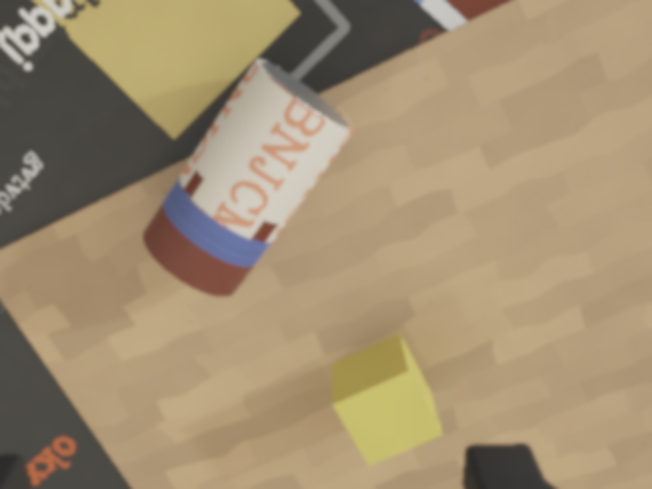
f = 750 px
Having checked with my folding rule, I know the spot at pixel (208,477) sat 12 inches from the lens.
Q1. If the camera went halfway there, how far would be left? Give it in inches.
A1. 6 inches.

